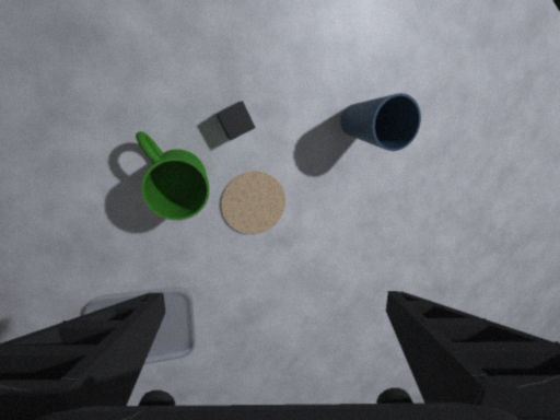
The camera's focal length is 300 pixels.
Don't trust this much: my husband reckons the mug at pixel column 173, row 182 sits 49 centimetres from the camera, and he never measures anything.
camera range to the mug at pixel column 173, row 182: 41.6 centimetres.
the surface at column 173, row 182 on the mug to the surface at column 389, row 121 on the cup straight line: 31.8 centimetres.
